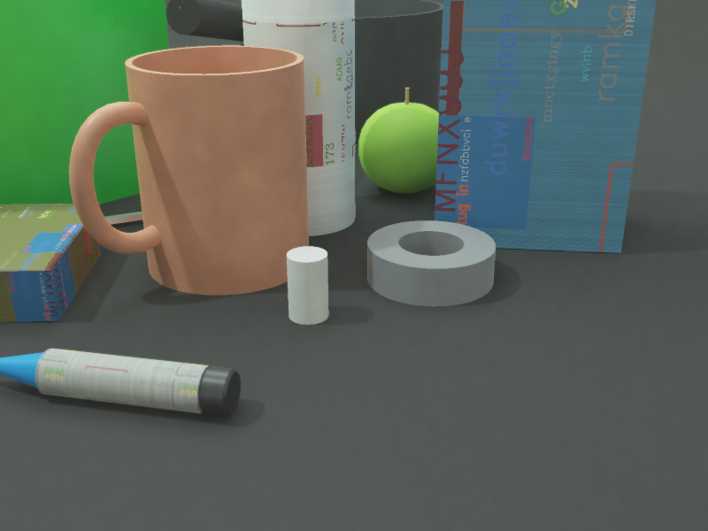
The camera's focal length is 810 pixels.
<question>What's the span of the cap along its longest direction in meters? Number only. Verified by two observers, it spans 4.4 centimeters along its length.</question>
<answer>0.044</answer>
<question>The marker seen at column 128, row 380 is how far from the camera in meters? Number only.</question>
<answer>0.372</answer>
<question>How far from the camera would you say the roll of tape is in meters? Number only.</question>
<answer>0.471</answer>
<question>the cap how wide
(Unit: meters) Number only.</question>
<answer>0.022</answer>
